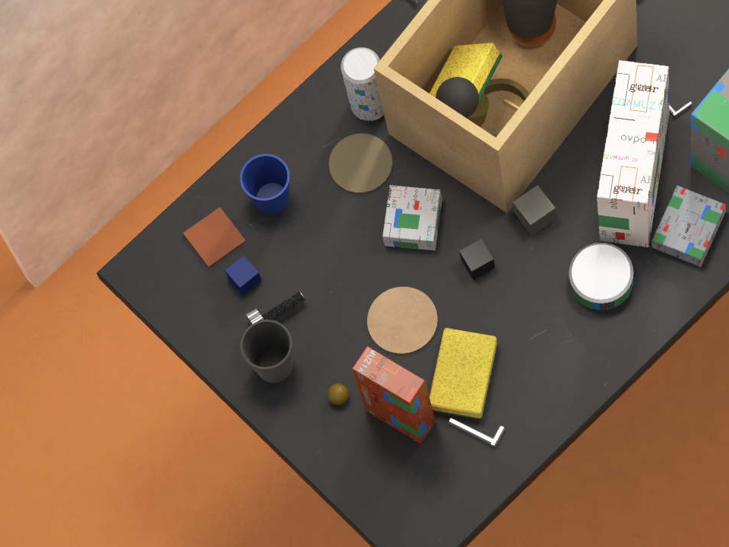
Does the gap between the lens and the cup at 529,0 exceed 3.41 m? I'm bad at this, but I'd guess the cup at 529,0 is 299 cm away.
yes
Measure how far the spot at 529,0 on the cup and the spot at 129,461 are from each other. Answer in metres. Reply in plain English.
Straight-line distance, the spot at 529,0 on the cup to the spot at 129,461: 1.09 m.
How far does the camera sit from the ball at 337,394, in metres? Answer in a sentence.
Measured from the camera, the ball at 337,394 is 4.01 m away.
